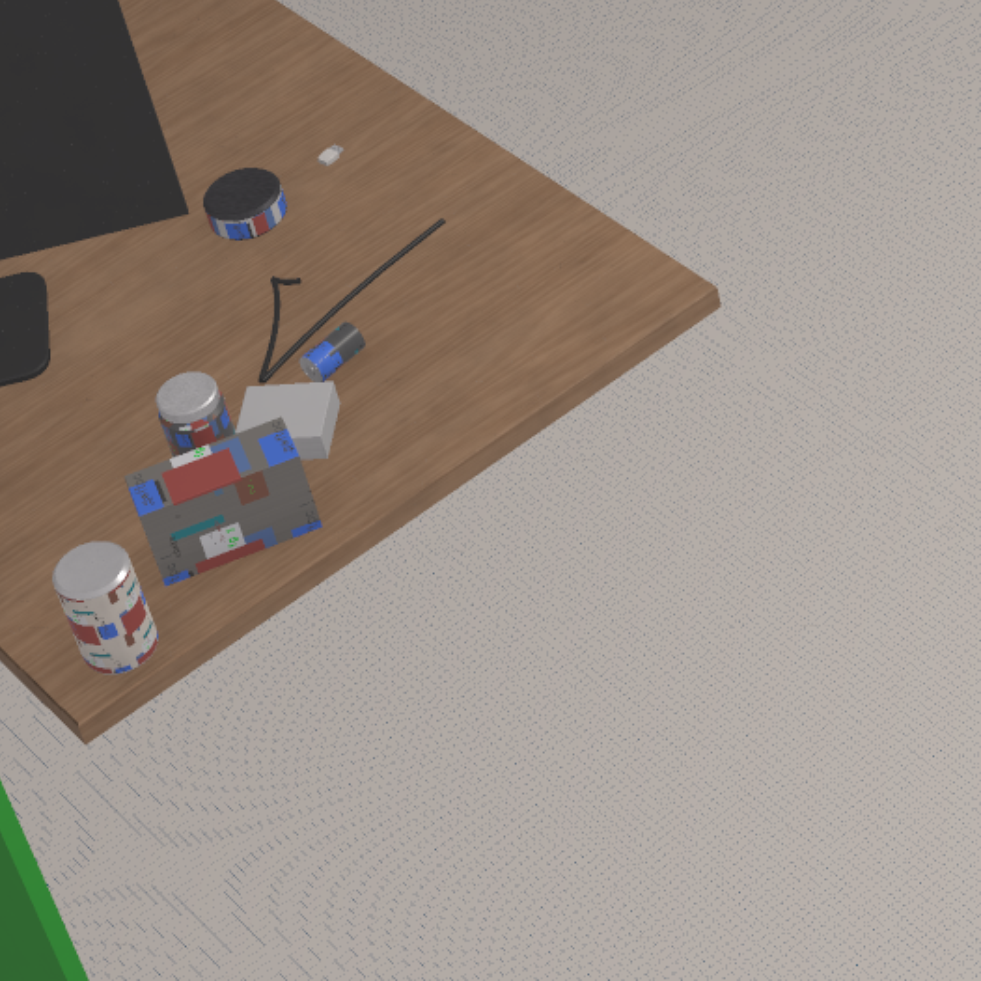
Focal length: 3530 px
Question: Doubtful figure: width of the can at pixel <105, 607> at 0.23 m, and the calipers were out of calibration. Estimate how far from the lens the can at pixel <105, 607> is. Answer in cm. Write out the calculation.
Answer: True size ≈ 7.0 cm
Edges: (70, 621), (141, 593)
Size in pixels = √((141 - 70)² + (621 - 593)²) = 76 px
Depth = focal length · true size / size in pixels = 3530 · 7.0 / 76 = 325.1 cm
